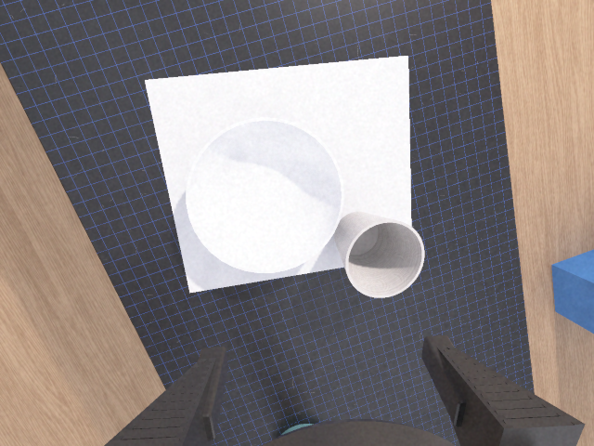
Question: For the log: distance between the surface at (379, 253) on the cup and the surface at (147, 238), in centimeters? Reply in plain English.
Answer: Taking depth into account, the surface at (379, 253) on the cup and the surface at (147, 238) are 28.9 centimetres apart.

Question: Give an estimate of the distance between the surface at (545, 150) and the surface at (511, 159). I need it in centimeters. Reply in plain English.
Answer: From the surface at (545, 150) to the surface at (511, 159) it is 12.9 centimetres.

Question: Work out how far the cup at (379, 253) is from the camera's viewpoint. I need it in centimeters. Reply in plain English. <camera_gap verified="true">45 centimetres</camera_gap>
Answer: The camera is separated from the cup at (379, 253) by 45 centimetres.

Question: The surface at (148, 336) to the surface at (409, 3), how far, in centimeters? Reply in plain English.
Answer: Measured point to point, the surface at (148, 336) and the surface at (409, 3) are 51.4 centimetres apart.

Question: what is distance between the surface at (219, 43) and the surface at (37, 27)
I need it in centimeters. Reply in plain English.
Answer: A straight line from the surface at (219, 43) to the surface at (37, 27) would be 17.8 centimetres long.

